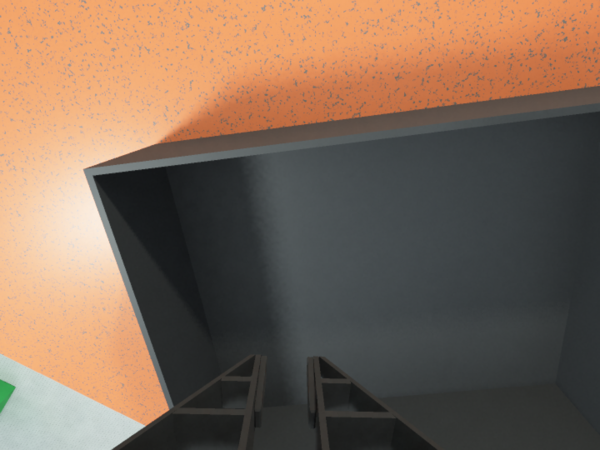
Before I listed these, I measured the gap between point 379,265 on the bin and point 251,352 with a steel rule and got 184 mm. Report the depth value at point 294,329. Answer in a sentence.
The depth is 394 mm.
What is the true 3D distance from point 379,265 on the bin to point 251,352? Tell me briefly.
184 mm
